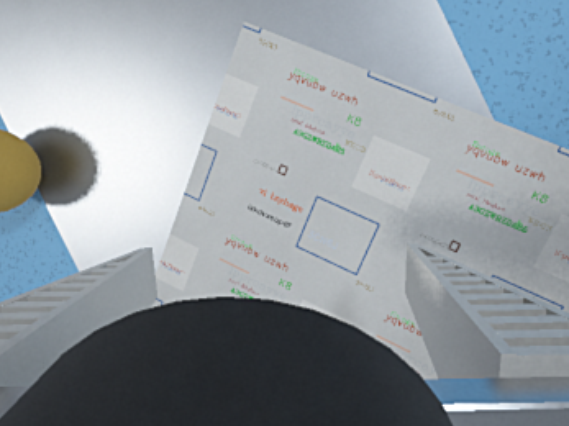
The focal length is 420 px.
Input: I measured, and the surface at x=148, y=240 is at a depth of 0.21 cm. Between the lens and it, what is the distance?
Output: 0.21 cm can't be right. It looks like about 0.209 metres.
